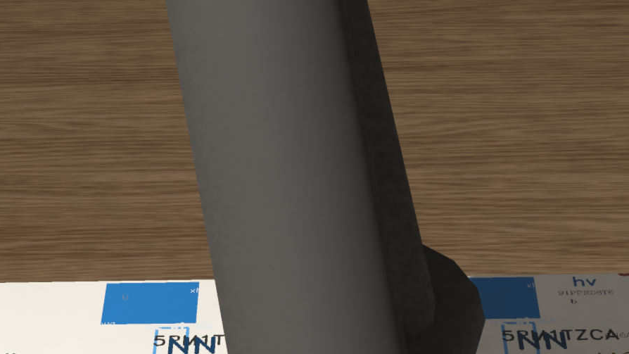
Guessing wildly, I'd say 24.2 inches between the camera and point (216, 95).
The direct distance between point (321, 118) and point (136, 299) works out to 15.5 inches.
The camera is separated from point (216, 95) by 20.7 inches.
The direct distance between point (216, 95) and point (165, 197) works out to 82.4 inches.
